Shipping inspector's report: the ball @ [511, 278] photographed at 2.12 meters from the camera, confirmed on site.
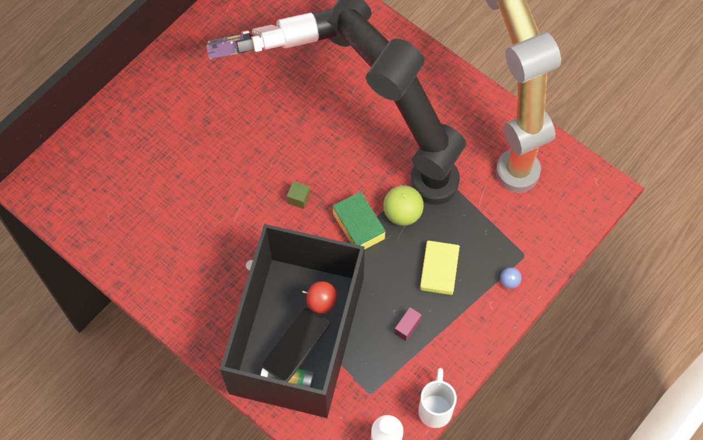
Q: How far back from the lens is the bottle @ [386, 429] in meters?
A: 1.92 meters
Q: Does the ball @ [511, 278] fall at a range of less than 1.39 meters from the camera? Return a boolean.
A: false
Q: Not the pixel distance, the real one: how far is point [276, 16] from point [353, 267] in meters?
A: 0.6 meters
